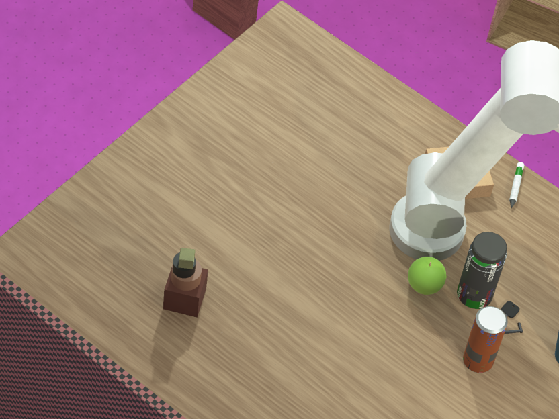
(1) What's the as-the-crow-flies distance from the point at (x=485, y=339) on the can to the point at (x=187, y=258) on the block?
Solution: about 1.7 ft
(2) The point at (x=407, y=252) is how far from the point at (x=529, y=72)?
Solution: about 1.6 ft
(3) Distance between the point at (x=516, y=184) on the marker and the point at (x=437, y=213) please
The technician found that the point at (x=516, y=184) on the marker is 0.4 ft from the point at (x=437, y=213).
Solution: 0.4 ft
